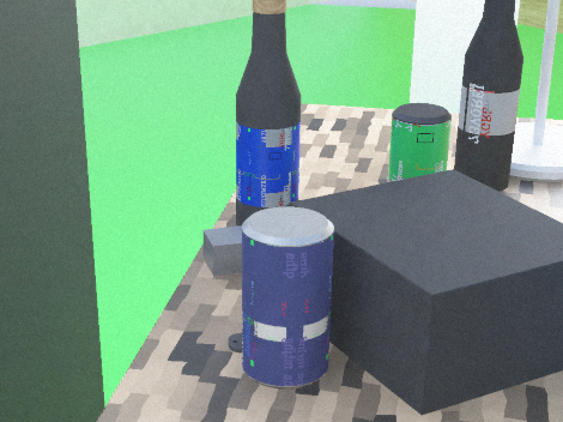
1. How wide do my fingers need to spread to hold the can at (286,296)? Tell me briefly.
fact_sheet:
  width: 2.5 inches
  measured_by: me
2.5 inches, going by the figure you gave.
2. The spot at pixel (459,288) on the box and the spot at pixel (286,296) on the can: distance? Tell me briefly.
4.7 inches
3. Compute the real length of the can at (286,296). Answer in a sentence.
It's 5.2 inches long.
